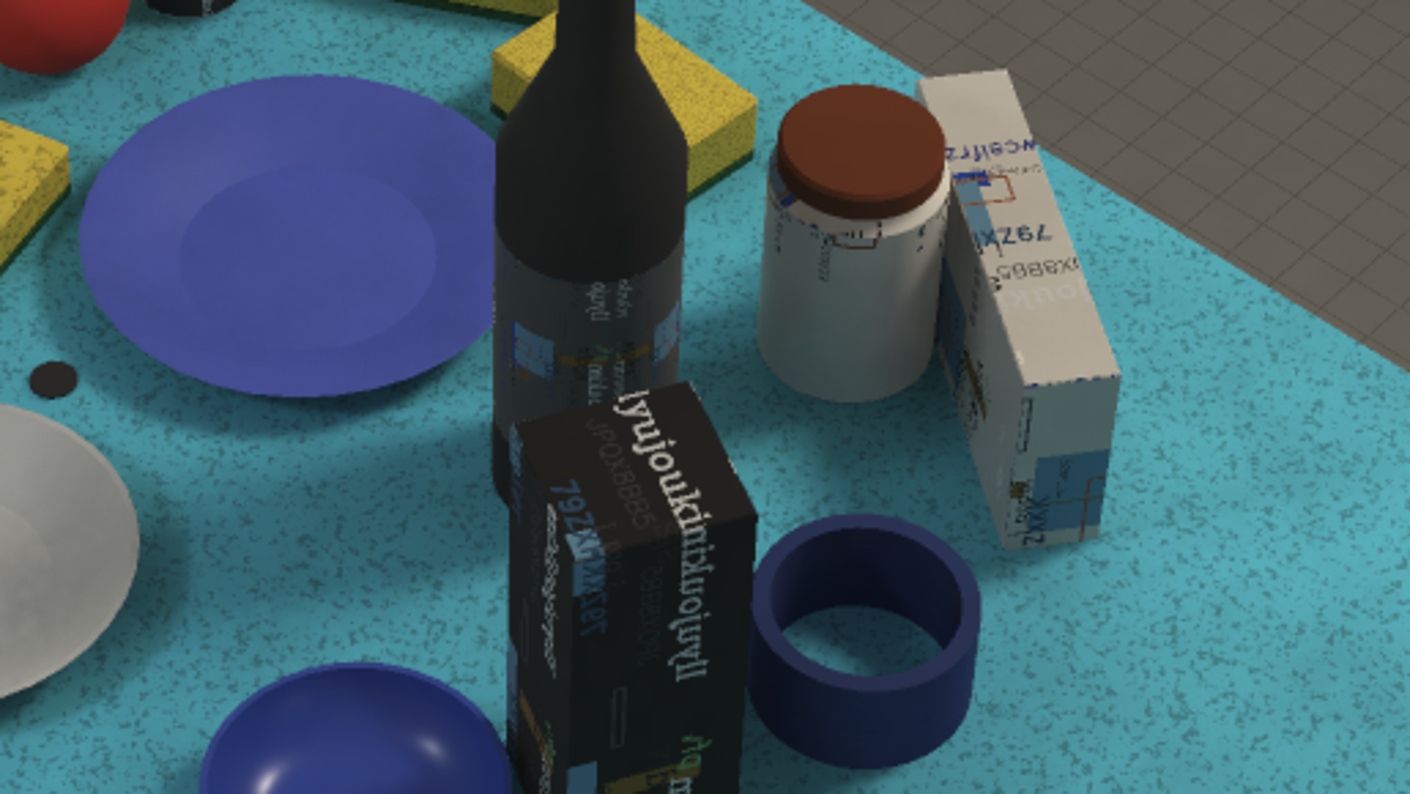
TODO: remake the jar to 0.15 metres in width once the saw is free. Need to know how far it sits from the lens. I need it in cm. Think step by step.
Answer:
Real span ~ 7.4 cm
Edge pixels: (765, 237), (943, 249)
Span in pixels = sqrt((943 - 765)**2 + (249 - 237)**2) = 178 px
Focal length ~ 4500 px
Depth = focal length * real span / span in pixels = 4500 * 7.4 / 178 = 187.1 cm
